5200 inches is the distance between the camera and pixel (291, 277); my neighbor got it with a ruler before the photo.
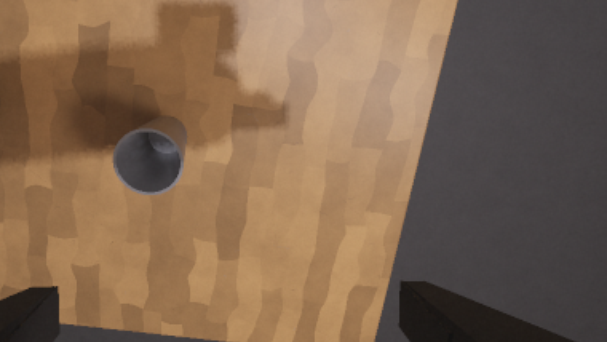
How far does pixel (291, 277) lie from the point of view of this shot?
5200 inches can't be right. It looks like about 22 inches.

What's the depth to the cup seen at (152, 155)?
18 inches

